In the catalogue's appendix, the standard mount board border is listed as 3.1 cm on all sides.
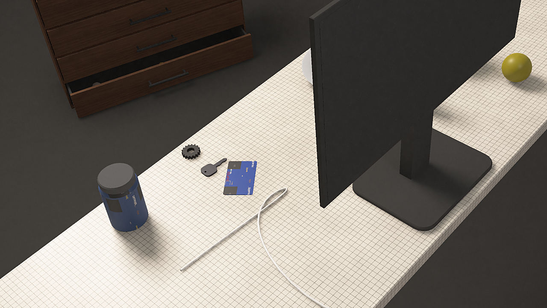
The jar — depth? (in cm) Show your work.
Actual size: about 6.5 cm
Endpoints: (103, 203), (141, 191)
Size in the image = sqrt((141 - 103)^2 + (203 - 191)^2) = 40 px
Focal length: about 740 px
Depth = focal length * actual size / size in the image = 740 * 6.5 / 40 = 120.2 cm
